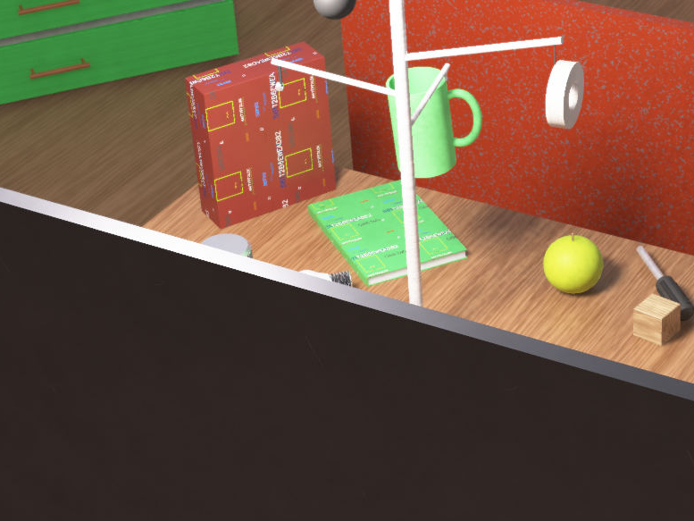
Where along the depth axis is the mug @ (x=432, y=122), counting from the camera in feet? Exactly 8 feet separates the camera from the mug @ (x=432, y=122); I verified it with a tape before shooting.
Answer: 8 feet
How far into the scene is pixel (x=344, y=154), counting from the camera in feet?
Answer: about 14 feet
